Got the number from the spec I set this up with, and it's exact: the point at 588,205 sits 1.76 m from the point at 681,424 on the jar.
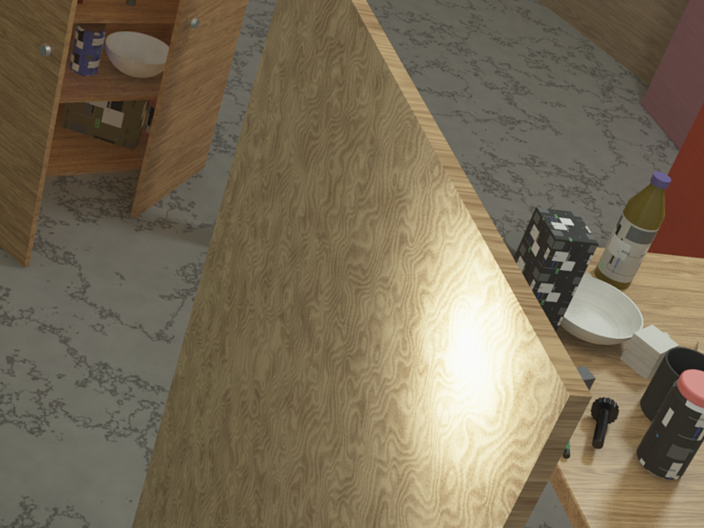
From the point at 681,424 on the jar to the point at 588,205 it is 1.76 m.
